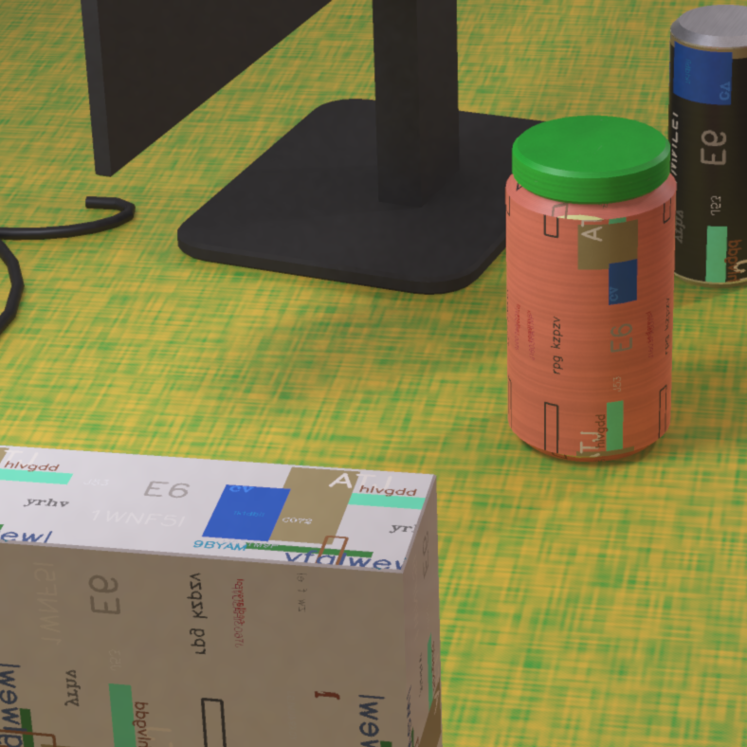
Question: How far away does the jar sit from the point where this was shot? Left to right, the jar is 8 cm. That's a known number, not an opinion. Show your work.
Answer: True size = 8.0 cm (from the question)
Edge pixels: (506, 288), (673, 288)
Size in pixels = 673 − 506 = 167 px
Focal length ≈ 2720 px
Depth = focal length × true size / size in pixels = 2720 × 8.0 / 167 = 130.3 cm
